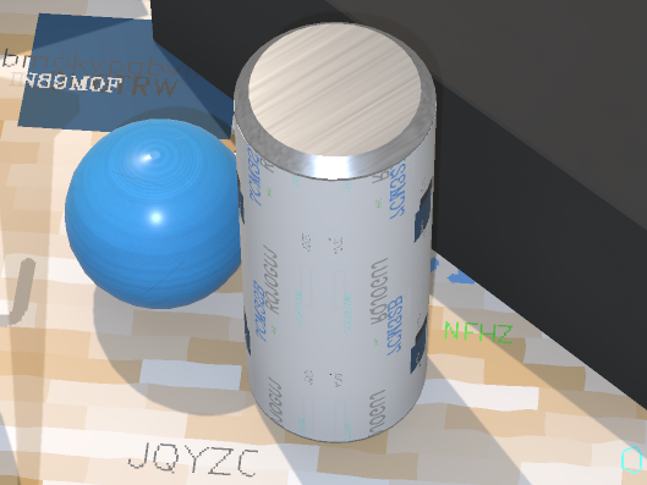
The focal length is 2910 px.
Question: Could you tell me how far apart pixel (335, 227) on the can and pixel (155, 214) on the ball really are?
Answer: 9.2 cm

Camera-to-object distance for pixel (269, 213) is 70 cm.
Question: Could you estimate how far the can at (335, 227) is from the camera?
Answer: 69.5 cm

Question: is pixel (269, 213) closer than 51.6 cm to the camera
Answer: no

